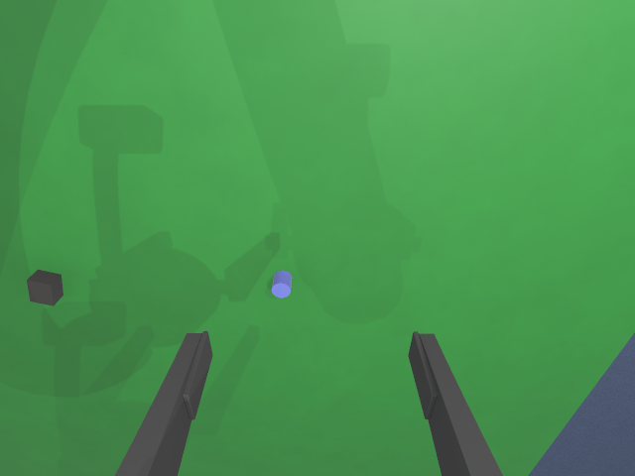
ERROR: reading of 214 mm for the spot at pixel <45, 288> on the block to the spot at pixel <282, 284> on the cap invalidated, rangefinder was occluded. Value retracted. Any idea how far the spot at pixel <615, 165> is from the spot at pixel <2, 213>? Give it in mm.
583 mm.

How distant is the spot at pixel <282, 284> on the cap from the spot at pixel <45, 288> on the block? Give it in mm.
253 mm.

